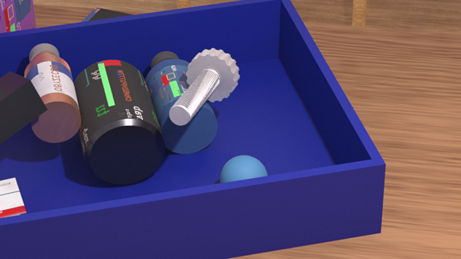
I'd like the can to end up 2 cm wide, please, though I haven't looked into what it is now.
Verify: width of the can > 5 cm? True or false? true
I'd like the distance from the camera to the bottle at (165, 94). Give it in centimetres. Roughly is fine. 109 cm
